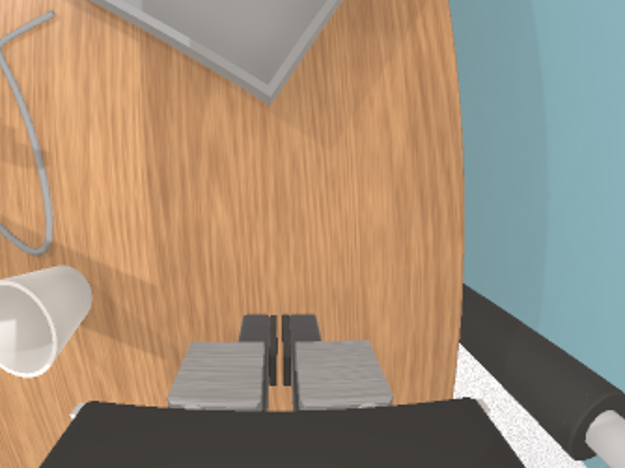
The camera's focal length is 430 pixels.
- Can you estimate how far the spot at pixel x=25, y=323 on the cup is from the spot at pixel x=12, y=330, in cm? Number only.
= 1.6
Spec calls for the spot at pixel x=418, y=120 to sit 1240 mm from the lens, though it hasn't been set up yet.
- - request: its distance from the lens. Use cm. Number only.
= 30.2
